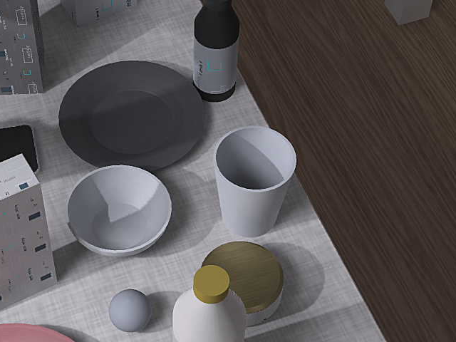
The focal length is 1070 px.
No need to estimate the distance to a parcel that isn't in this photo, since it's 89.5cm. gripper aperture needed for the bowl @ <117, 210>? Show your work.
Depth ≈ 112.5 cm
Opposite edges: (65, 211), (170, 211)
Span in the image = 170 − 65 = 105 px
Actual span = depth × span in the image ÷ focal length = 112.5 × 105 ÷ 1070 = 11.0 cm
